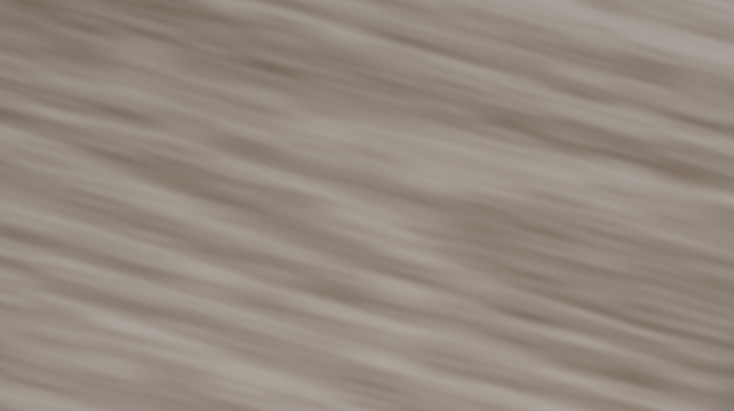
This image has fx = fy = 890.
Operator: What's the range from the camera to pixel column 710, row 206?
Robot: It's roughly 215 mm from the lens.
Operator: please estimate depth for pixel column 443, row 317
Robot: Roughly 218 mm.
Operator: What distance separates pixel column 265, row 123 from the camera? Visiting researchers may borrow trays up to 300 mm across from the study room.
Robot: It's roughly 234 mm from the lens.
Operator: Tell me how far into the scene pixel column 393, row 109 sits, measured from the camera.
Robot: Depth: 230 mm.
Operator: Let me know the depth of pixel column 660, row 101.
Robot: Around 223 mm.
